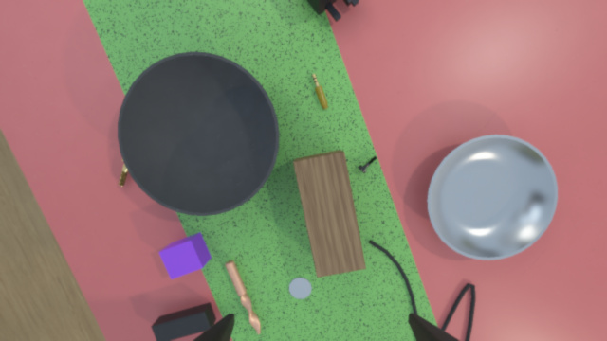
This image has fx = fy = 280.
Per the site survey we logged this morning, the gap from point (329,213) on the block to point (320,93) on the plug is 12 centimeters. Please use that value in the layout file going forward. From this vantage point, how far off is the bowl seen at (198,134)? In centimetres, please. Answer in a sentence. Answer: It's 29.5 cm away.
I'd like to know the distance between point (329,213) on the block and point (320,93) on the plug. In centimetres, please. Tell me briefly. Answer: 12 cm
